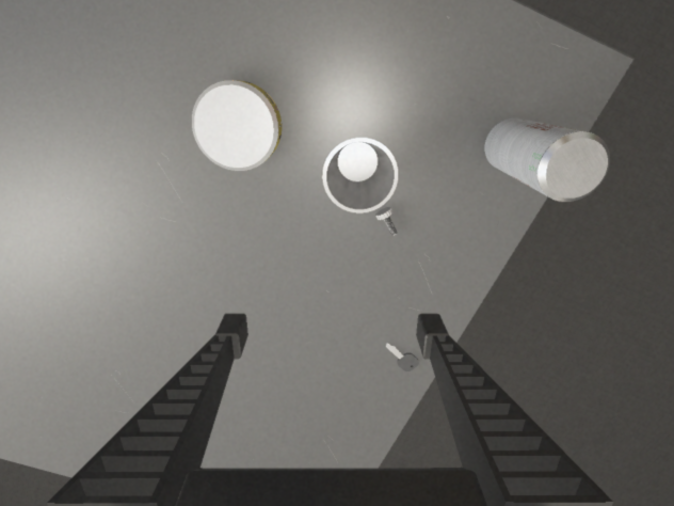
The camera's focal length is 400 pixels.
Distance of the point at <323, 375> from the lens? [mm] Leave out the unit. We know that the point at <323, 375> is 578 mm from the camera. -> 578
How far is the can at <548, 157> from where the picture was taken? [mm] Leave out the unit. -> 314
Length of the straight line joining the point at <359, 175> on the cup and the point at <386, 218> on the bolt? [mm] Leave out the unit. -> 59
